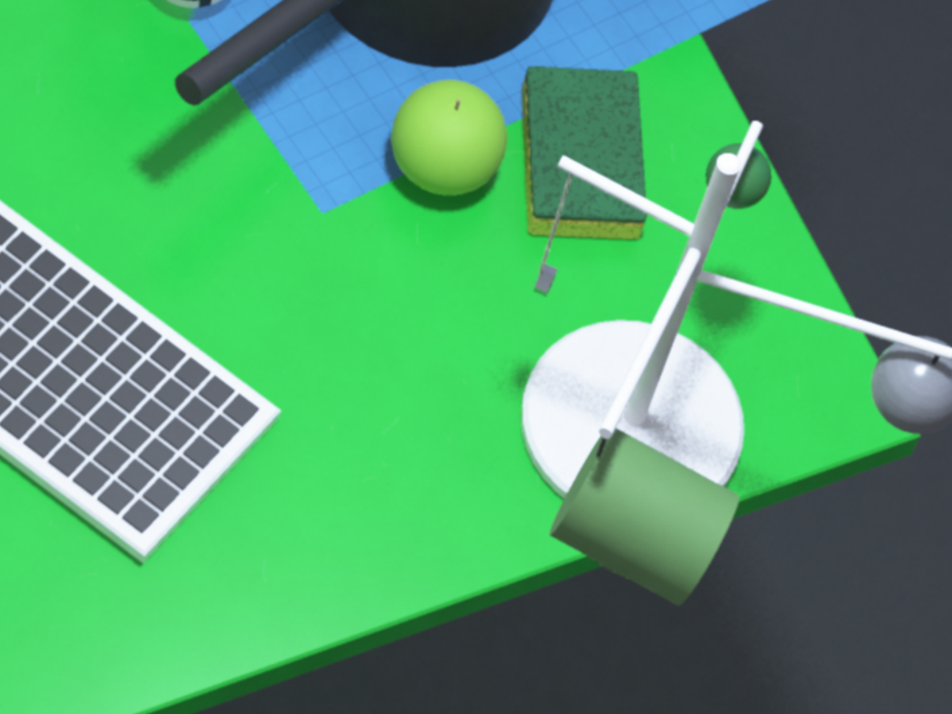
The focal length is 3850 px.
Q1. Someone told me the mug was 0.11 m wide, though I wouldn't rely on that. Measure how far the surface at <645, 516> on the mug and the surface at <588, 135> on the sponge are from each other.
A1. 0.42 m

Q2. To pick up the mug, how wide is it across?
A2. 0.09 m

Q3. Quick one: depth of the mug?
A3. 2.11 m

